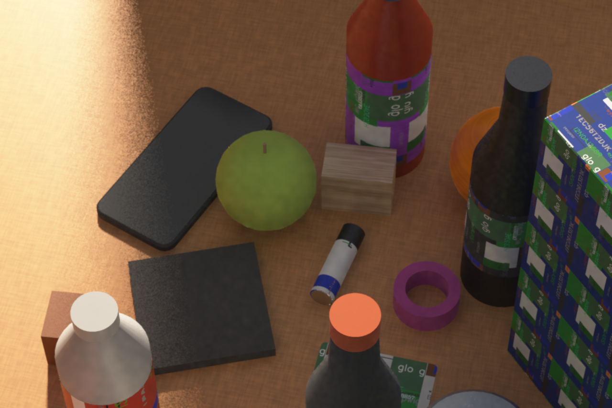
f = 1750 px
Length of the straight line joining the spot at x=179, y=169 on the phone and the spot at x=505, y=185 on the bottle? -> About 29.5 centimetres
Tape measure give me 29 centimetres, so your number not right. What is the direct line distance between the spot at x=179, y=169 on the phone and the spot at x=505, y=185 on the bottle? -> 29 centimetres
